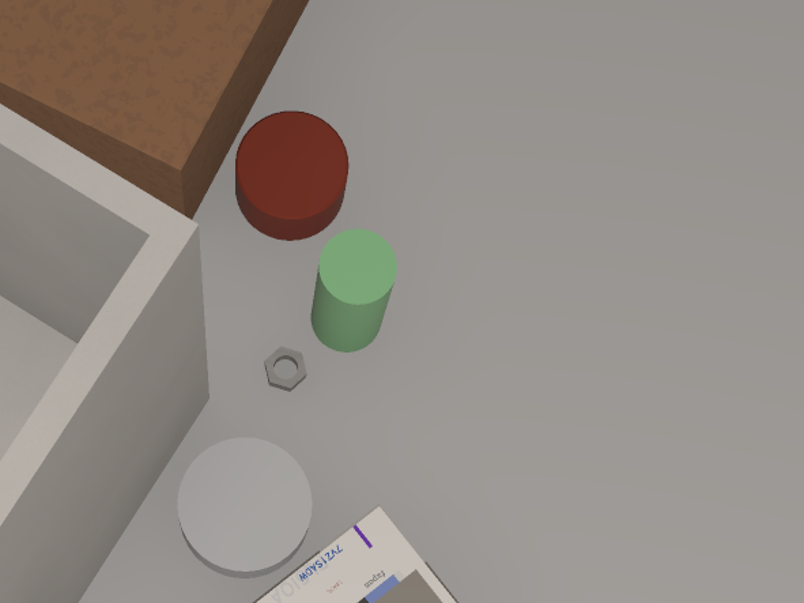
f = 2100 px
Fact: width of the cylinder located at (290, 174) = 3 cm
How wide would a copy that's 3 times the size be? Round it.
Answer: 9 cm
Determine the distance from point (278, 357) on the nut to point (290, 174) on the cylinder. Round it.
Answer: 5 cm
